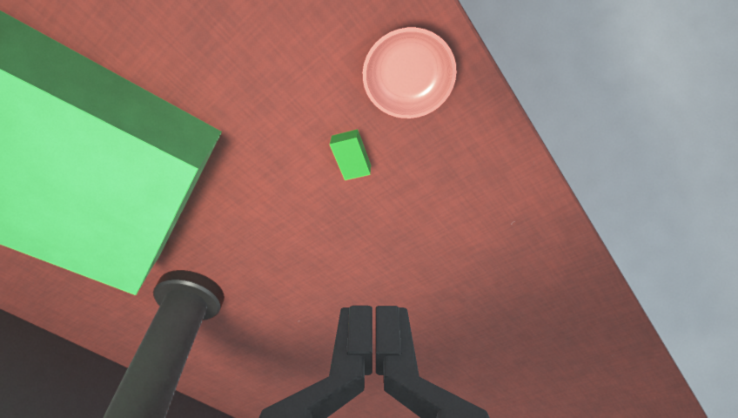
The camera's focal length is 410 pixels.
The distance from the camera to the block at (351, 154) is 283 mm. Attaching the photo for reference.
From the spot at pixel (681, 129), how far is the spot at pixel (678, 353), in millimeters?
907

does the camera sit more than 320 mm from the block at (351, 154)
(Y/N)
N

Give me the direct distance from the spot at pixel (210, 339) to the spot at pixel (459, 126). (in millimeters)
378

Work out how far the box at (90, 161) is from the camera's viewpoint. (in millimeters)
254

